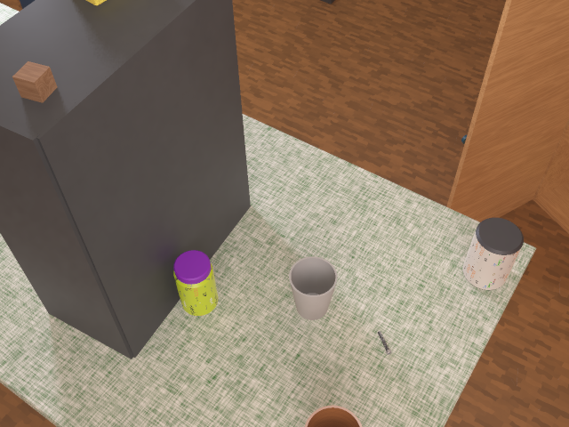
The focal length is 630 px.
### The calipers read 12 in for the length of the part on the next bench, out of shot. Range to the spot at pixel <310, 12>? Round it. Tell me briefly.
About 114 in.

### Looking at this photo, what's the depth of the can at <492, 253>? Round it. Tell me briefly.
About 39 in.

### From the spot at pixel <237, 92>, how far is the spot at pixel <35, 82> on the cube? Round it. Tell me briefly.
~15 in

